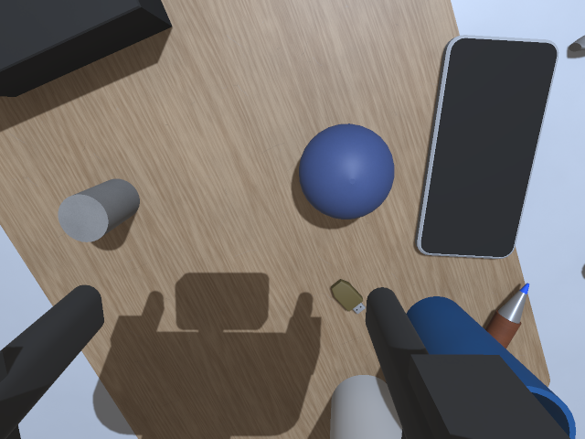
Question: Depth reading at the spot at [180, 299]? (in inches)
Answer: 11.5

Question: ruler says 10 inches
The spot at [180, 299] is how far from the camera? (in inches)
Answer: 10

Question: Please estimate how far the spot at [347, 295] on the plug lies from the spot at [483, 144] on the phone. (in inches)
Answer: 4.6

